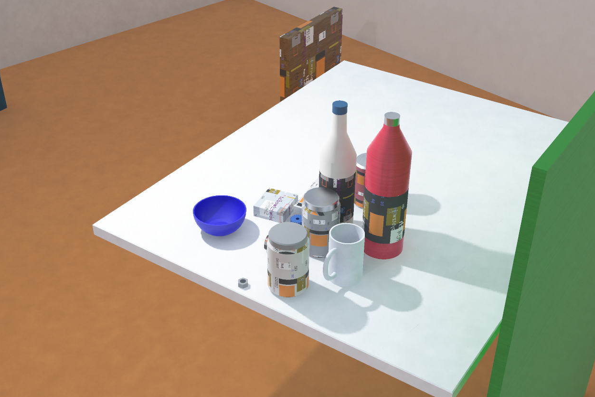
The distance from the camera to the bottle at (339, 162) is 1.6m.
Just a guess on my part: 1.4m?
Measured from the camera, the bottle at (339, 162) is 1.6m away.
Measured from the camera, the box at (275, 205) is 1.8m away.
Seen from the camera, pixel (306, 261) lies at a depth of 1.5m.
